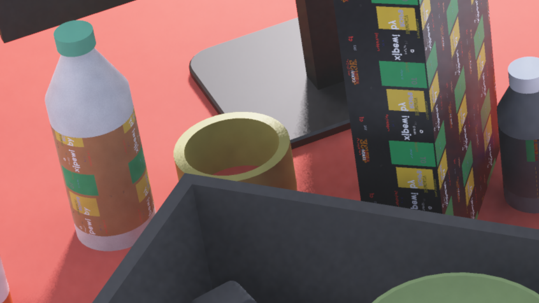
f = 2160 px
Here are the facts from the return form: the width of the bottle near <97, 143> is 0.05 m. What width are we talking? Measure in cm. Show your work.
Actual span = 5.0 cm (given)
No estimate is needed, so the answer is 5.0 cm.
